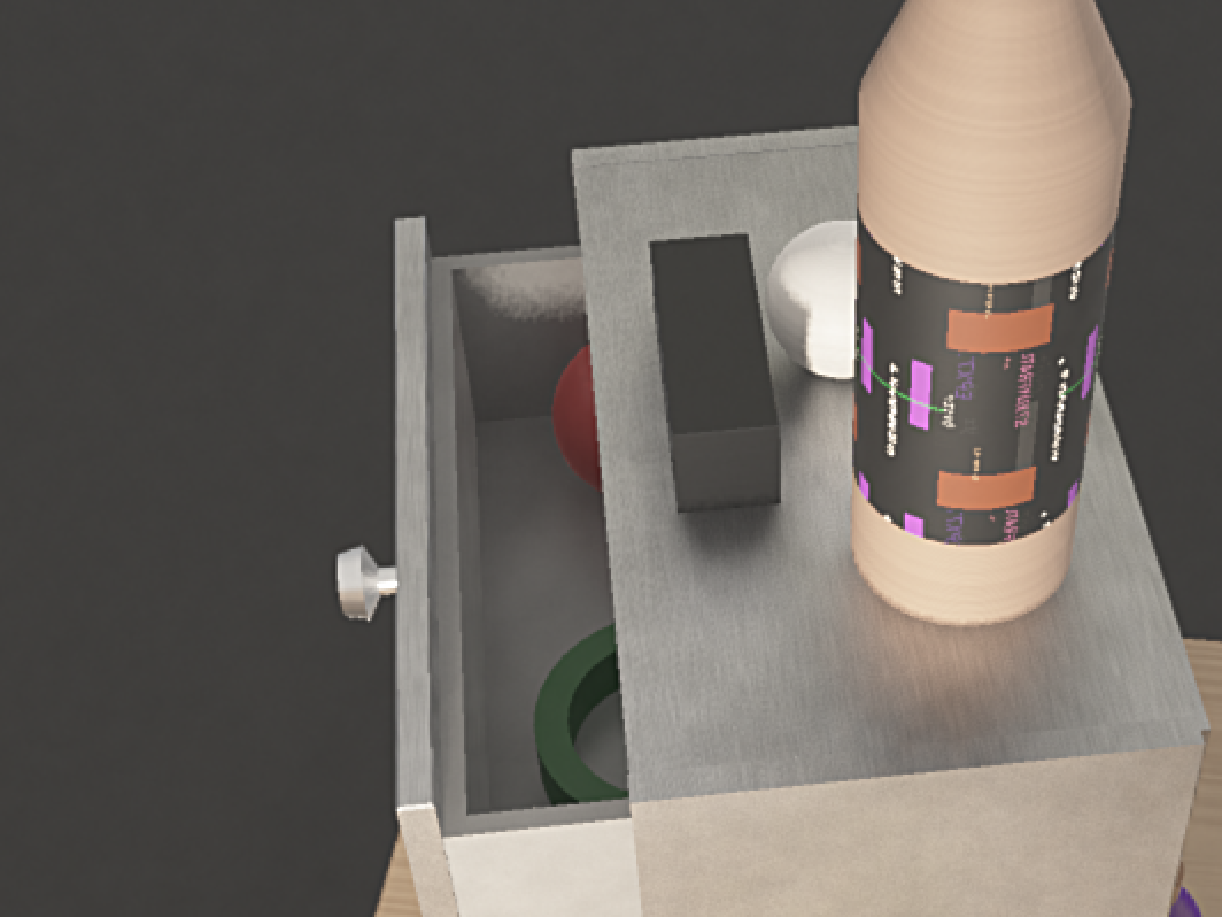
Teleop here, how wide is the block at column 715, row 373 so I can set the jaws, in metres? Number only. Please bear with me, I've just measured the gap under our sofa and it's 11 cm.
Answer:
0.037
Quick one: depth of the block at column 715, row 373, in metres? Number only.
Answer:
0.751
